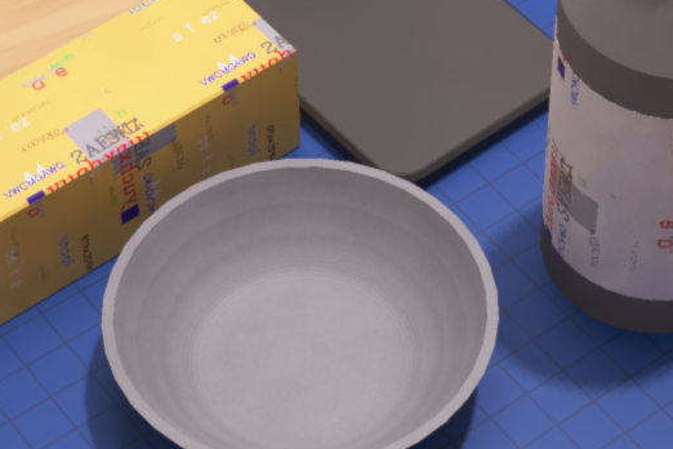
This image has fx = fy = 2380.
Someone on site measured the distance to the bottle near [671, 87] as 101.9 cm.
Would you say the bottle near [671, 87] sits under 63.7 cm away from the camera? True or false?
false
